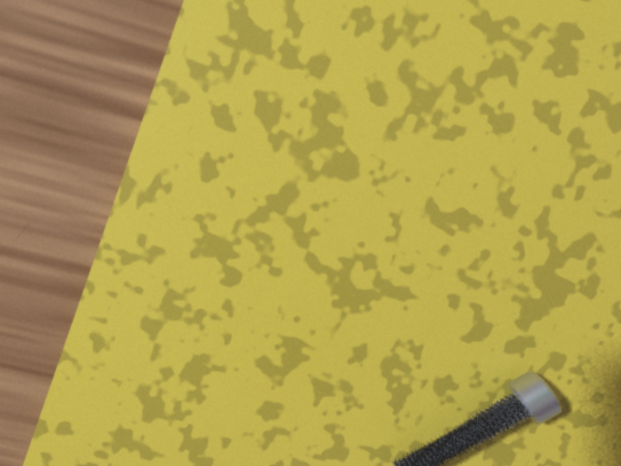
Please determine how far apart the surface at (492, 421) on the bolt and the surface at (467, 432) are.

Approx. 0.7 centimetres.

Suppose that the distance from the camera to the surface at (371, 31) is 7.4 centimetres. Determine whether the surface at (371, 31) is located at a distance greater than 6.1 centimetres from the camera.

Yes.

